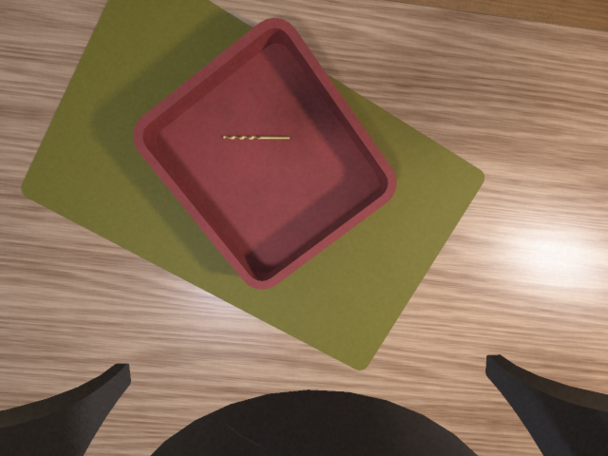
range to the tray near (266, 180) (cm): 29.4
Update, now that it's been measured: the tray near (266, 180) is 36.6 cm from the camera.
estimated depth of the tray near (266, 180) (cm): 36.6
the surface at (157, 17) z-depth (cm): 34.2
